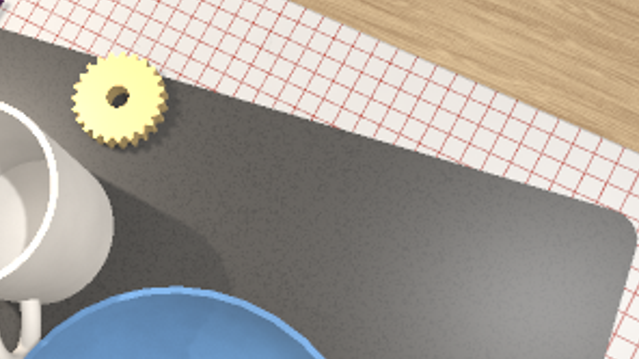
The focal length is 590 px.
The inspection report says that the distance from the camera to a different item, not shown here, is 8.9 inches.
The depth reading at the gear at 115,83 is 12.8 inches.
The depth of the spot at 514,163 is 13.2 inches.
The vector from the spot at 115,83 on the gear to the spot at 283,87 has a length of 3.7 inches.
